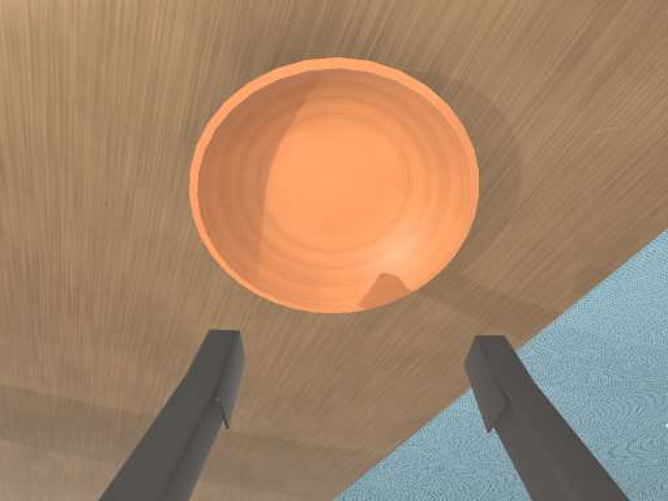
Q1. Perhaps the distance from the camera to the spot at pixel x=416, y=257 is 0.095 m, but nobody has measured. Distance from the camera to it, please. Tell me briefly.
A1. Roughly 0.167 m from the viewpoint.

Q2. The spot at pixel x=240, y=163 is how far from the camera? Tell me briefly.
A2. 0.145 m, roughly.

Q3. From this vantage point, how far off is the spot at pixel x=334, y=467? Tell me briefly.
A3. Close to 0.353 m.

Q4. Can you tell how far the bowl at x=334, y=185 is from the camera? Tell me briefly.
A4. Somewhere near 0.159 m.

